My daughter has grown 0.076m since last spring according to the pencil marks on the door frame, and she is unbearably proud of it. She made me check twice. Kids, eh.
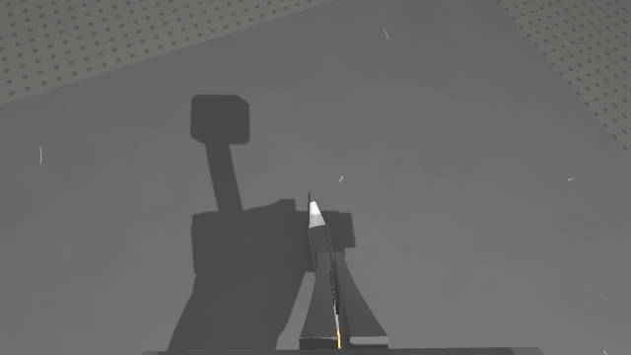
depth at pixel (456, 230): 0.282m
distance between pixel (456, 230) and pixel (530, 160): 0.105m
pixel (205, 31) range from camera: 1.473m
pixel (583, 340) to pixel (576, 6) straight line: 2.051m
